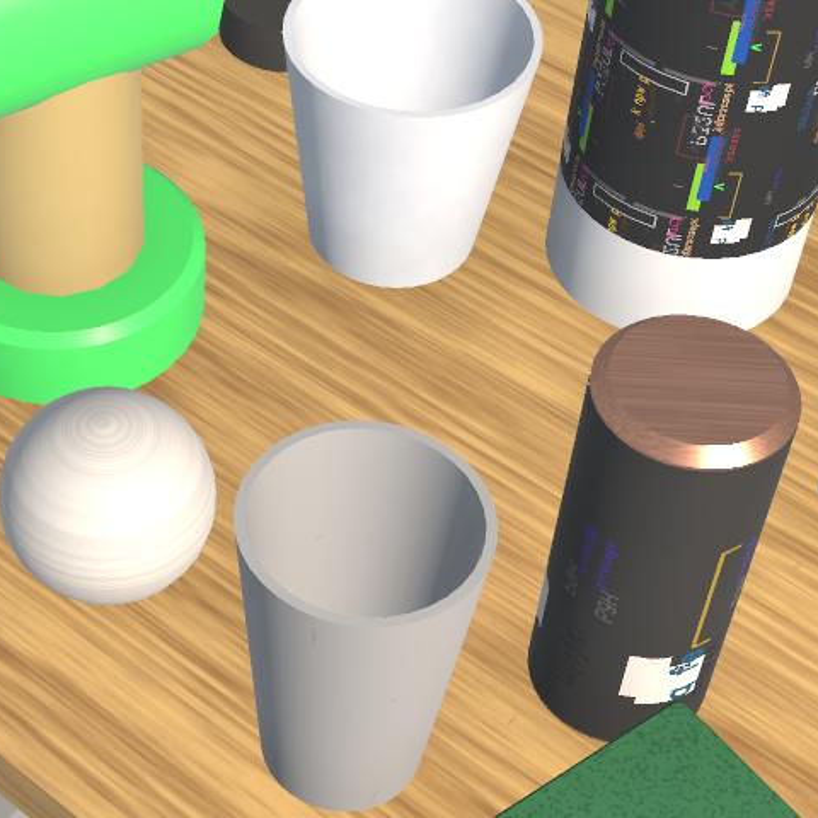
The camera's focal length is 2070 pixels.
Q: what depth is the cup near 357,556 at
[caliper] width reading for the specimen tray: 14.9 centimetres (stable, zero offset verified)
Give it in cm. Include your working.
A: Real span ≈ 6.1 cm
Opposite edges: (247, 627), (477, 600)
Span in the image = √((477 - 247)² + (627 - 600)²) = 232 px
Depth = focal length · real span / span in the image = 2070 · 6.1 / 232 = 54.4 cm
